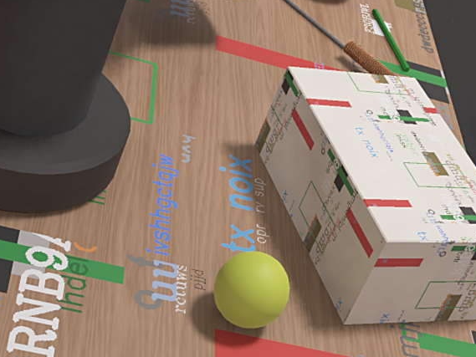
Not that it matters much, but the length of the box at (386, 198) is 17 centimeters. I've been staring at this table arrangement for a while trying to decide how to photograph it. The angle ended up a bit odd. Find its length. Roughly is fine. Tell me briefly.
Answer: 17 centimeters end to end.
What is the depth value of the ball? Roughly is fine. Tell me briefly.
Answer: Depth: 61 centimeters.
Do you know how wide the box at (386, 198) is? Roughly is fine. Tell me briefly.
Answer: 11 centimeters
